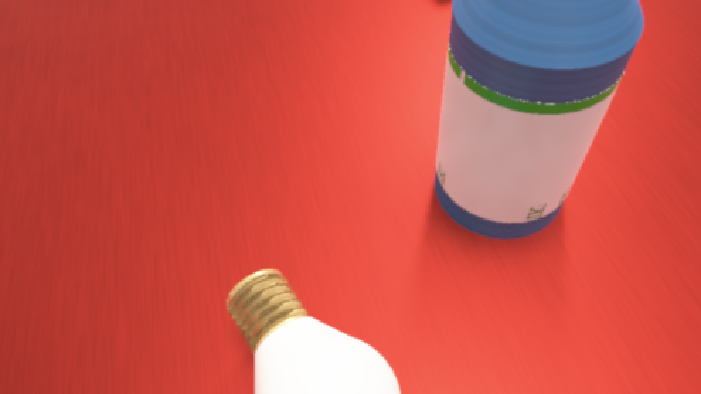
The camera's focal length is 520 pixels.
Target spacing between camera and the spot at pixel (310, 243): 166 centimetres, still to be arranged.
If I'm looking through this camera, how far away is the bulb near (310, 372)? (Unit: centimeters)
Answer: 16.8 cm
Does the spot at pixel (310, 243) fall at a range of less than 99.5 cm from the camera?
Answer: yes
